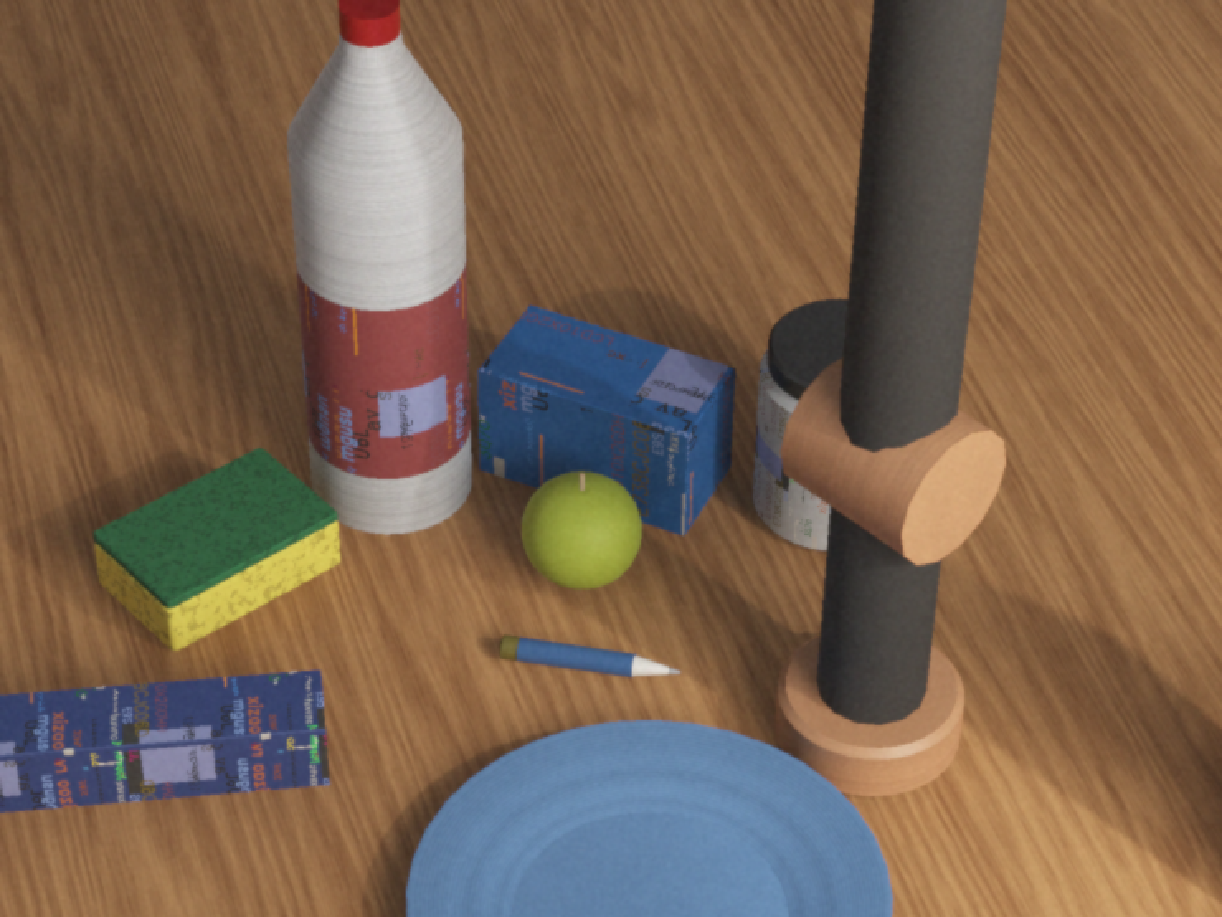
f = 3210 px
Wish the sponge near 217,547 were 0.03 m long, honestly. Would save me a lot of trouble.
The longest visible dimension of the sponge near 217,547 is 0.12 m.
